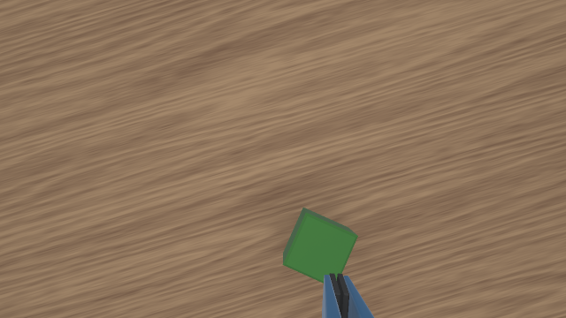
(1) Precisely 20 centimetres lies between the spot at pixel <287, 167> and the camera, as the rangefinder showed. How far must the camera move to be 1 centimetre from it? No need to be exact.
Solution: 19 centimetres
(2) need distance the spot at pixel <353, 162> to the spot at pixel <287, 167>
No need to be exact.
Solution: 4 centimetres
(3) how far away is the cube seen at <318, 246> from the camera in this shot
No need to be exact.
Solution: 17 centimetres
